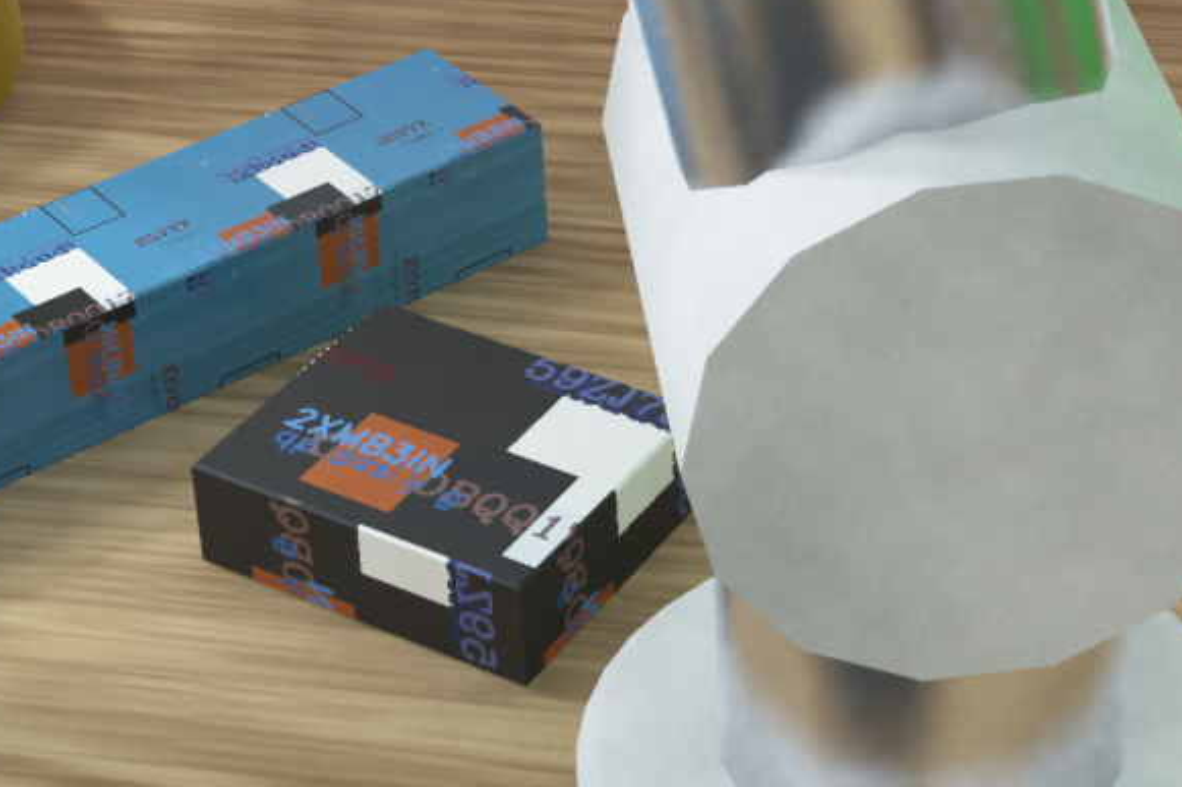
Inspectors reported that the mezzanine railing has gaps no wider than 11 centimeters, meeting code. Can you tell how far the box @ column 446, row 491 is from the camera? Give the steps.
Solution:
True size ≈ 9.0 cm
Edge pixels: (258, 410), (644, 561)
Apparent size = √((644 - 258)² + (561 - 410)²) = 414 px
Focal length ≈ 3430 px
Depth = focal length × true size / apparent size = 3430 × 9.0 / 414 = 74.6 cm
